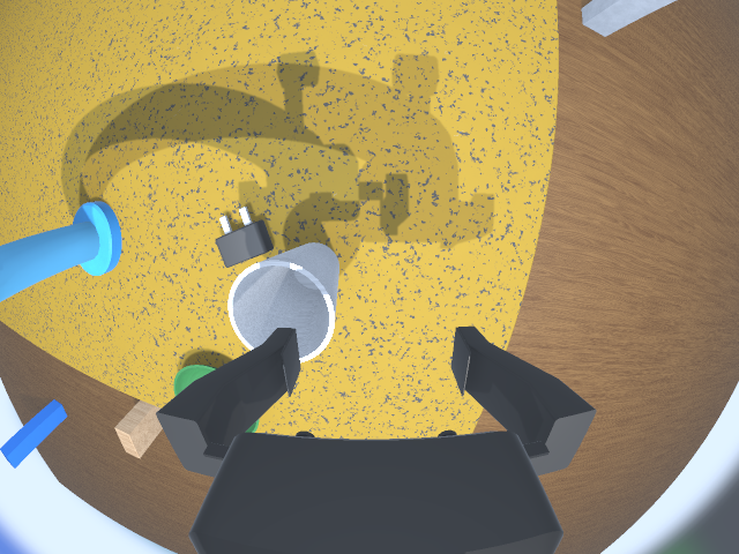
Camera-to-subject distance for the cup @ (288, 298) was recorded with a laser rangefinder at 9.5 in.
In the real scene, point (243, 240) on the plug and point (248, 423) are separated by 7 in, point to point.
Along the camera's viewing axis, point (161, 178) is 9.8 in out.
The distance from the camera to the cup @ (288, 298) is 9.5 in.
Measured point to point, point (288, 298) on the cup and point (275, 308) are 1 in apart.
